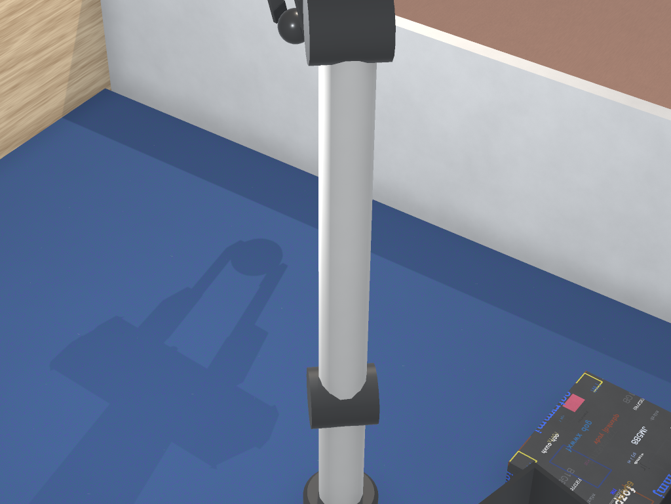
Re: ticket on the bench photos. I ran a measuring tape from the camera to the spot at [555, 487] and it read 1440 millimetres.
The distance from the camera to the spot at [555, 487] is 1440 millimetres.
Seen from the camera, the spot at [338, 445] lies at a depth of 1465 millimetres.
